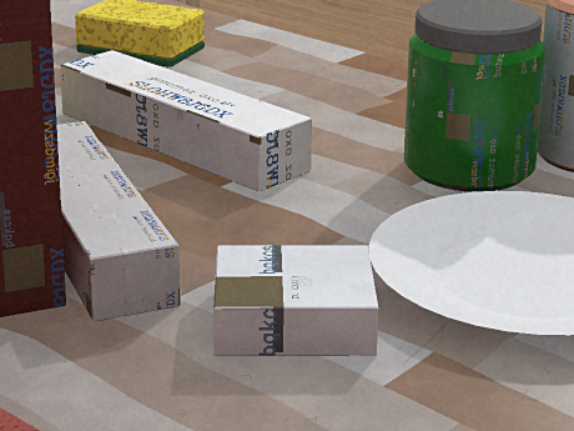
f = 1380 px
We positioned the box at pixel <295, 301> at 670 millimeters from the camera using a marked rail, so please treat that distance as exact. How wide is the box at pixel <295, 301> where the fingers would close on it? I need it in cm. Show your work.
Distance ≈ 67.0 cm (as stated)
Opposite edges: (215, 300), (376, 300)
Apparent size = 376 - 215 = 161 px
Actual size = distance * apparent size / focal length = 67.0 * 161 / 1380 = 7.8 cm
